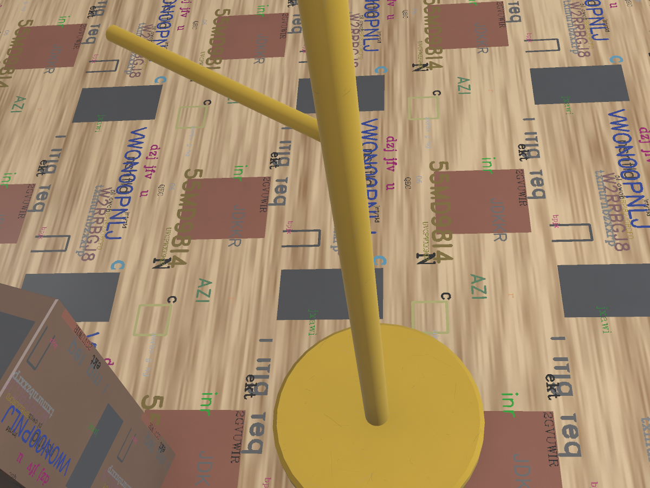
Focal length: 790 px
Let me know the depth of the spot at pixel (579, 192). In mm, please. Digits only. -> 599
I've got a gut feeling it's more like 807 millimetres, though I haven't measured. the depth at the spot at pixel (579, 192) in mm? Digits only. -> 599
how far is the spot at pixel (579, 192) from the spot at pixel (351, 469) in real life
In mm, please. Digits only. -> 276
